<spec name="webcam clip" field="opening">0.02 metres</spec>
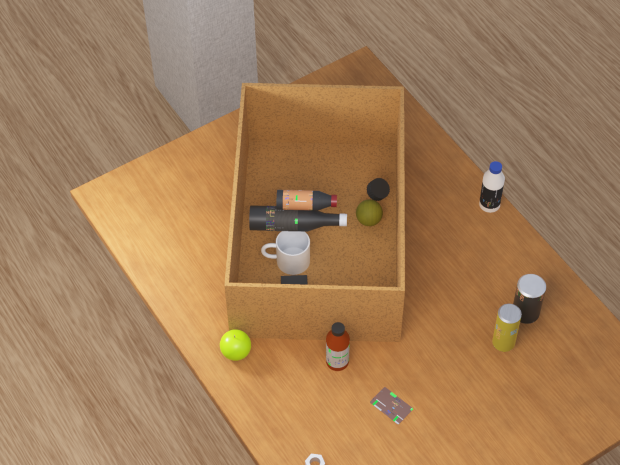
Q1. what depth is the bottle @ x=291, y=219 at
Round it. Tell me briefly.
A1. The camera depth at the bottle @ x=291, y=219 is 3.3 metres.

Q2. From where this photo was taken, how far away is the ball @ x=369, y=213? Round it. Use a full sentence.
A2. The range from the camera to the ball @ x=369, y=213 is 3.4 metres.

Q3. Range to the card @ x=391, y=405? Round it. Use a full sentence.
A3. The z-distance from the camera to the card @ x=391, y=405 is 3.1 metres.

